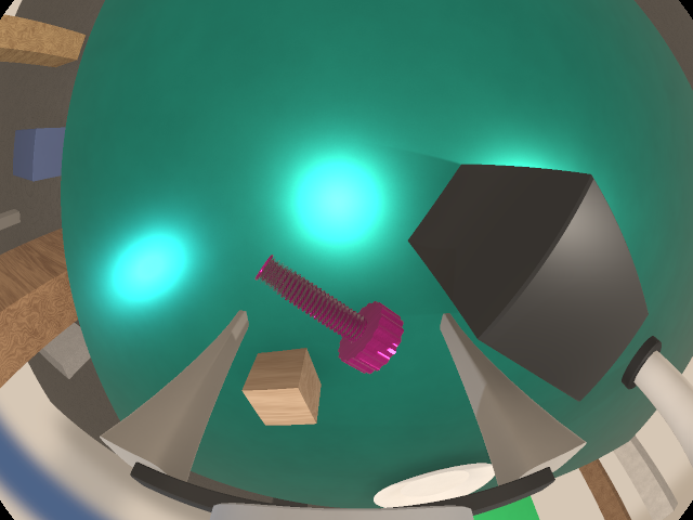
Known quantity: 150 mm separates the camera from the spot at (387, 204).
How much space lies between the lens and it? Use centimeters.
15
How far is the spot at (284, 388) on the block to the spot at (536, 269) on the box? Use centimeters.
15.1
